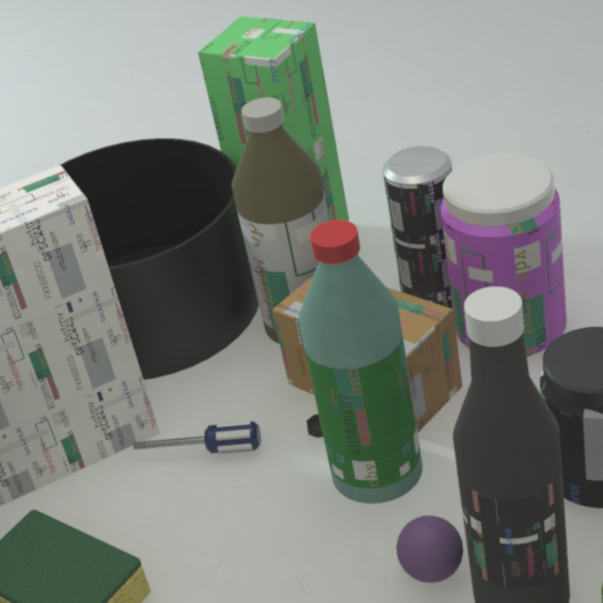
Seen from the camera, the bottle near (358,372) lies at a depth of 832 mm.
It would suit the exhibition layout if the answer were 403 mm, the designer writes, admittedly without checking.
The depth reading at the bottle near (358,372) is 832 mm.
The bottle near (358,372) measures 64 mm across.
